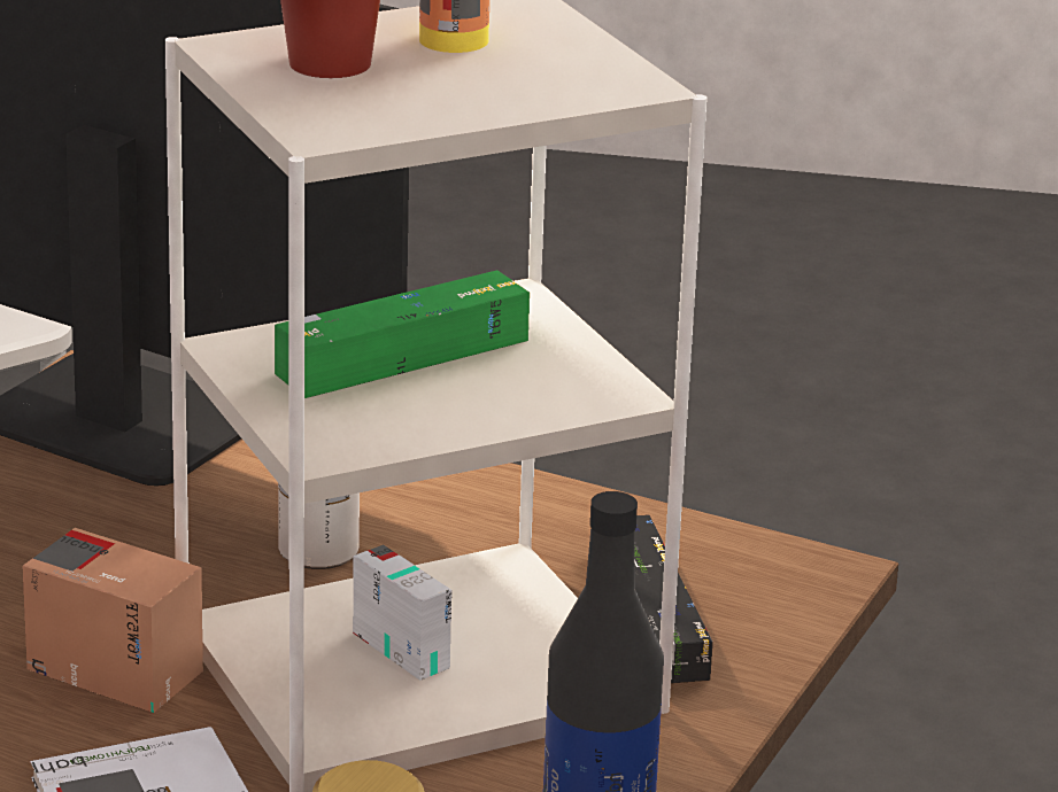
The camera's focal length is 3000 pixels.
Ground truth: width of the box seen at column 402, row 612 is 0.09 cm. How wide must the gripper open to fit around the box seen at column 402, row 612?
About 0.09 m, going by the photo. Is 0.09 cm a typo?
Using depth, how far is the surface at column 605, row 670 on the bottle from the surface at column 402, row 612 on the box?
Around 0.33 m, point to point.
